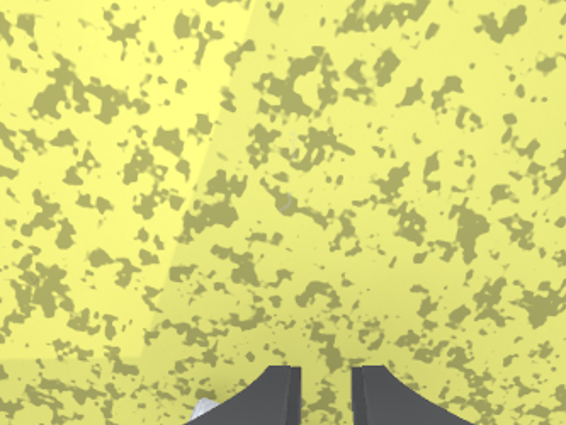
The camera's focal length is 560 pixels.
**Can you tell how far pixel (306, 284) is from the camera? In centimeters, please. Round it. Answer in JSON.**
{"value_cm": 12}

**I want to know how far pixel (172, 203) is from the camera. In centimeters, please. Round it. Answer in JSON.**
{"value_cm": 11}

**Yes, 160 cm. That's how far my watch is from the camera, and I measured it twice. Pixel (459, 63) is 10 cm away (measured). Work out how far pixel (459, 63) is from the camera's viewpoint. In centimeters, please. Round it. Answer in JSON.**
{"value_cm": 10}

